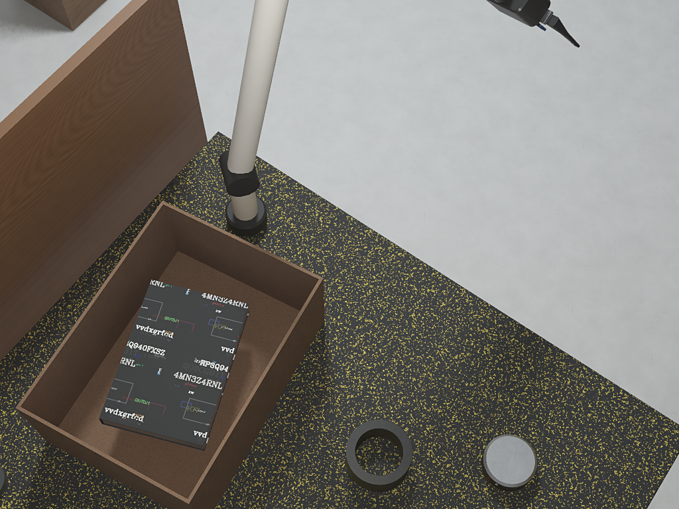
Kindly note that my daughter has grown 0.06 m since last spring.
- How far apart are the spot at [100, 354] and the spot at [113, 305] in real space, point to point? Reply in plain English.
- It comes to 0.1 m.
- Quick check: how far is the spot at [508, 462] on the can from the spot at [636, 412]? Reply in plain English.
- They're about 0.25 m apart.
